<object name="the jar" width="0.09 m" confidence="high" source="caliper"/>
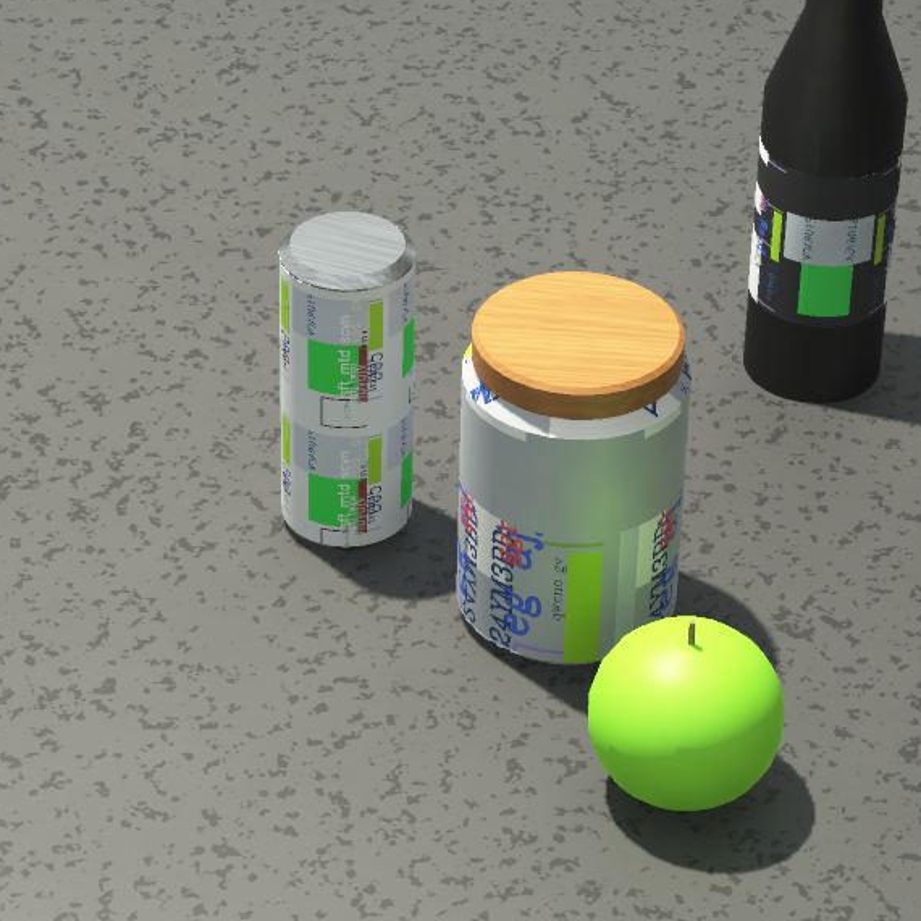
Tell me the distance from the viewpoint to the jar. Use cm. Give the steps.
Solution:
Actual span = 9.0 cm (given)
Edge pixels: (459, 462), (683, 473)
Apparent span = √((683 − 459)² + (473 − 462)²) = 224 px
Focal length ≈ 3680 px
Distance from the camera = focal length × actual span / apparent span = 3680 × 9.0 / 224 = 147.9 cm
